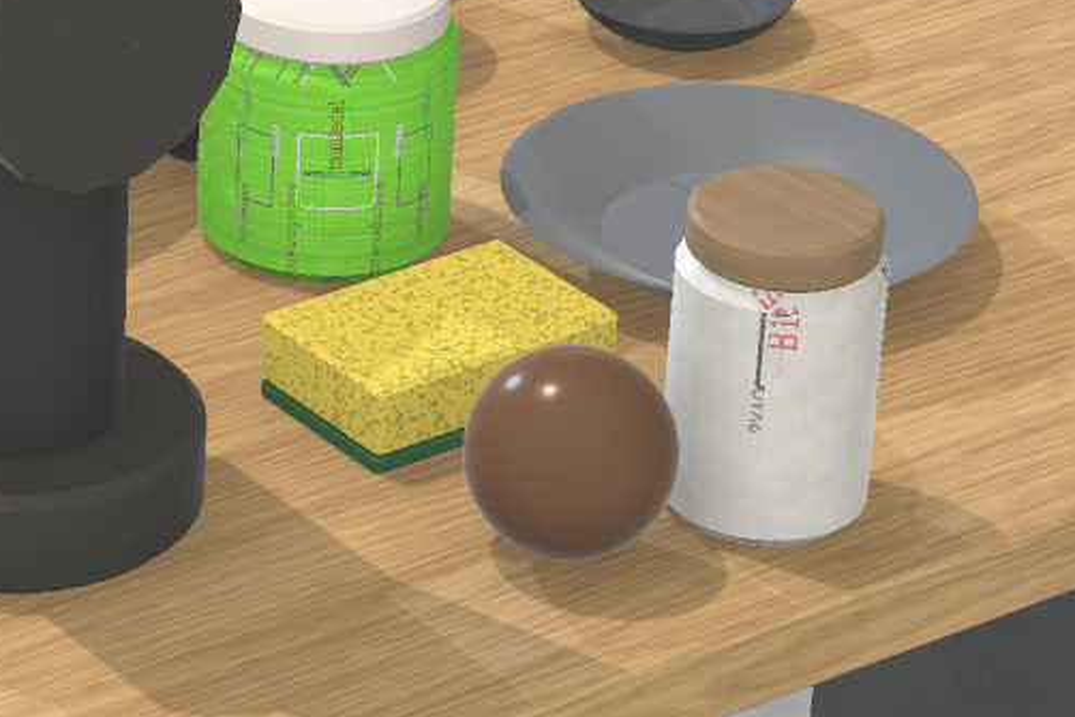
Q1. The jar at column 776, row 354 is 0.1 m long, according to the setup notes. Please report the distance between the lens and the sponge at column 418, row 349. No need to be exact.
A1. approximately 1.5 m

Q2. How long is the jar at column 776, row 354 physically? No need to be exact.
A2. 0.1 m

